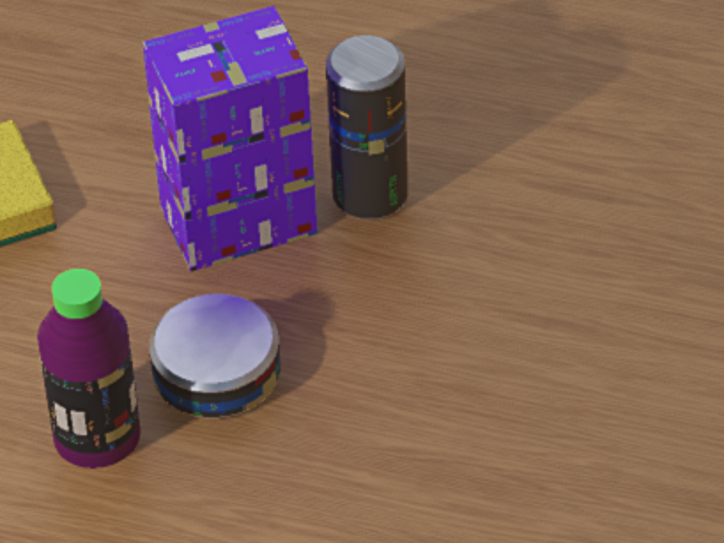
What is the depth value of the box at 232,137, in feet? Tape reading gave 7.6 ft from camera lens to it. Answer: 7.6 ft
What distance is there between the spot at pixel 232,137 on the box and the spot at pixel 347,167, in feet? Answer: 0.4 ft
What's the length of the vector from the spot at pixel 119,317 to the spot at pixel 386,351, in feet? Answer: 0.7 ft
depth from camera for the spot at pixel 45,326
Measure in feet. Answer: 7.3 ft
